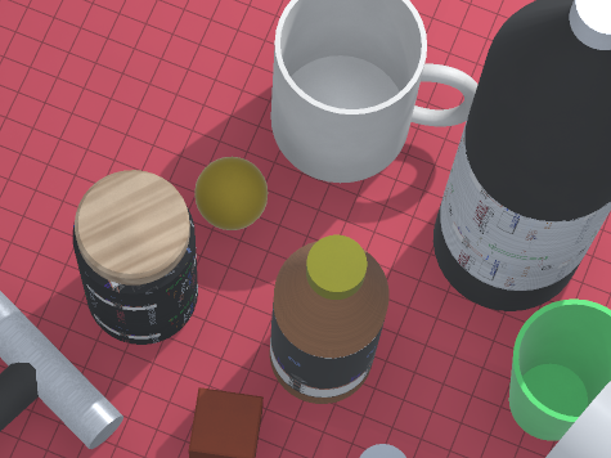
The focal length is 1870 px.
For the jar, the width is 62 mm.
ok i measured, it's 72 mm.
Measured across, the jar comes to 72 mm.
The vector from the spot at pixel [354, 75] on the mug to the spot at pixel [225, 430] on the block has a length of 282 mm.
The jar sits 1127 mm from the camera.
